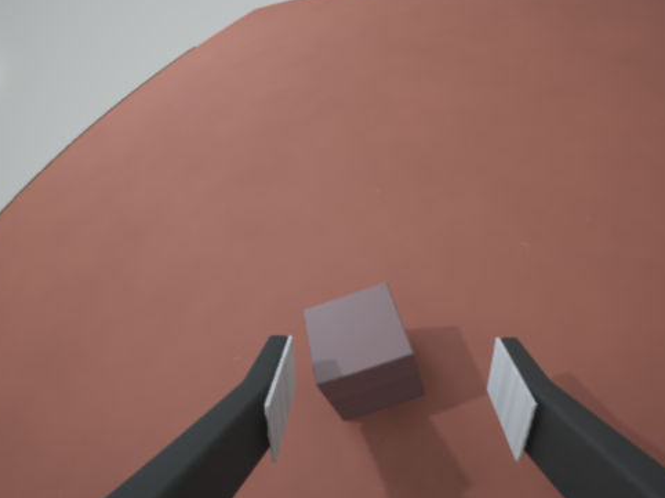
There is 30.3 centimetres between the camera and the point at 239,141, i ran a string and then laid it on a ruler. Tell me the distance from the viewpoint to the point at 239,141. 30.3 centimetres
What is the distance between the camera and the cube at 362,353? 11.6 centimetres
